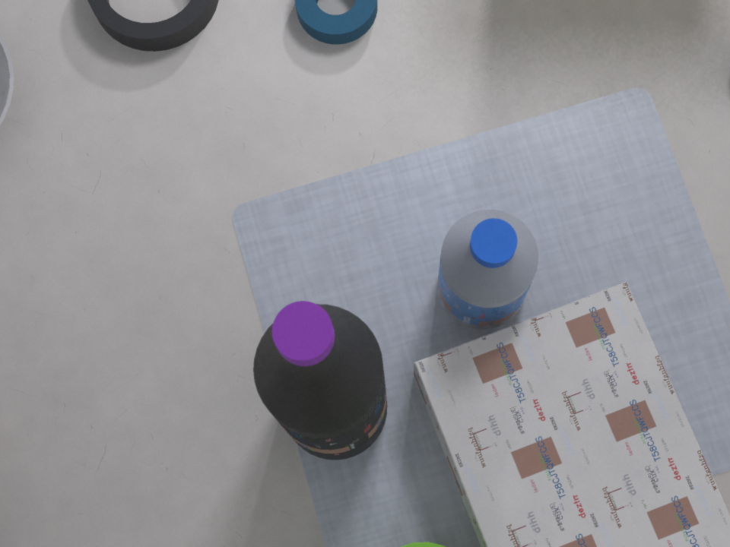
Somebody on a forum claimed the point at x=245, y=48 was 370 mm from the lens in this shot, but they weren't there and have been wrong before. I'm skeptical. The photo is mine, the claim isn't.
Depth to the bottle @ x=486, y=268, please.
799 mm

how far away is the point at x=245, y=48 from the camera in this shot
966 mm

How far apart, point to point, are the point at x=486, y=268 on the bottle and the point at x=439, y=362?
84 mm

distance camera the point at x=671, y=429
829 mm

